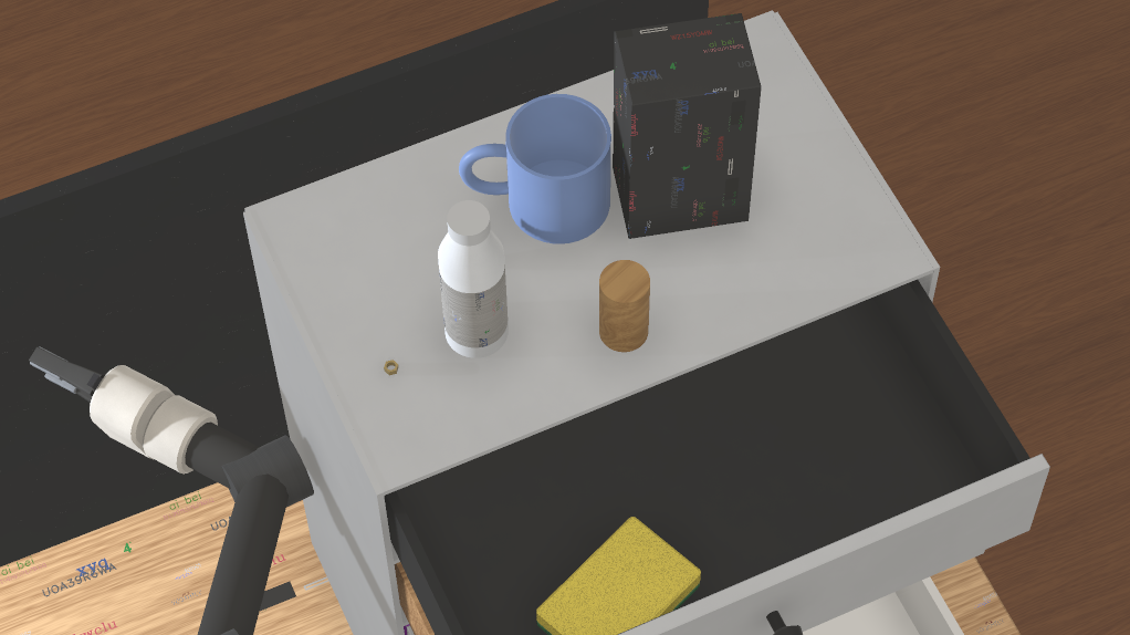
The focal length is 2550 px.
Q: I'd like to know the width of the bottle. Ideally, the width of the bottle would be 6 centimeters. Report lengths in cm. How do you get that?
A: Depth ≈ 182.5 cm
Opposite edges: (440, 281), (505, 276)
Size in pixels = √((505 - 440)² + (281 - 276)²) = 65 px
True size = depth · size in pixels / focal length = 182.5 · 65 / 2550 = 4.7 cm
